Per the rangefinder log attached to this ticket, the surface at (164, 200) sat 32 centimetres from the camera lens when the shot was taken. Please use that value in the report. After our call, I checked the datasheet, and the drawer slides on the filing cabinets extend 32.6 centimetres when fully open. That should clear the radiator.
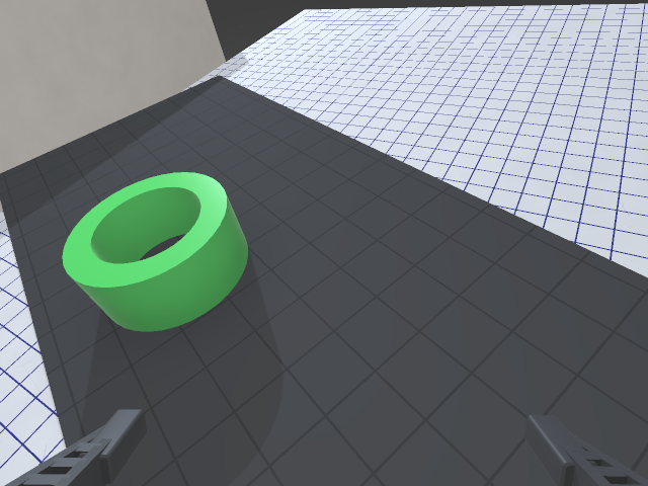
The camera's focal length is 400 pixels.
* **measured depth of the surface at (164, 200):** 32 centimetres
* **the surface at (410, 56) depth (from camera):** 53.6 centimetres
